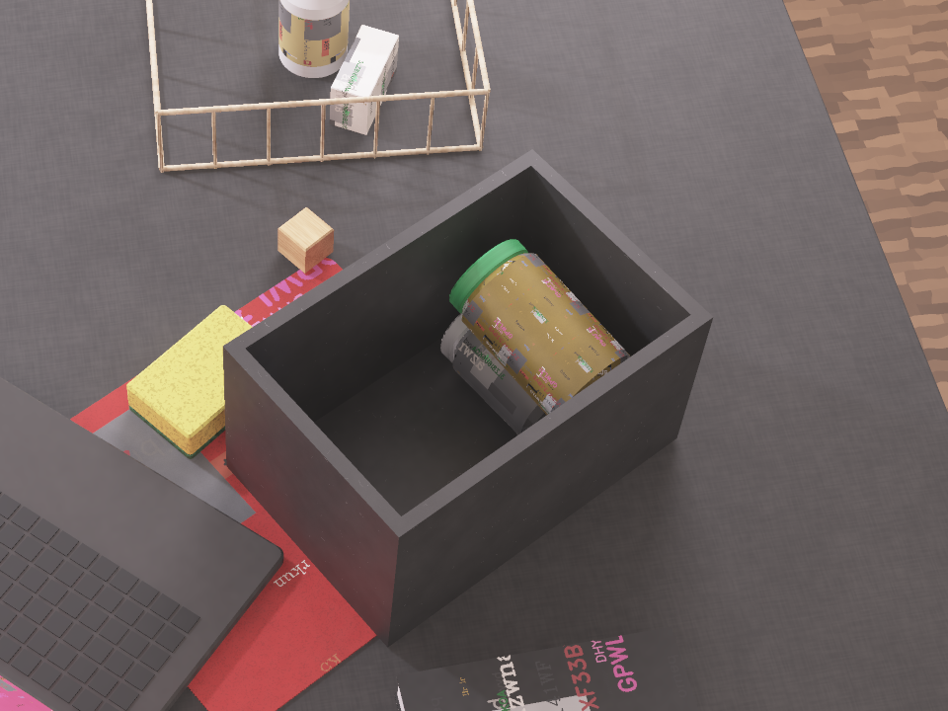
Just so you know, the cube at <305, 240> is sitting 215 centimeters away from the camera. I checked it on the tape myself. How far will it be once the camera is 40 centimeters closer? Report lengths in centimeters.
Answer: 175
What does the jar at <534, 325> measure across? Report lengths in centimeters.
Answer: 9
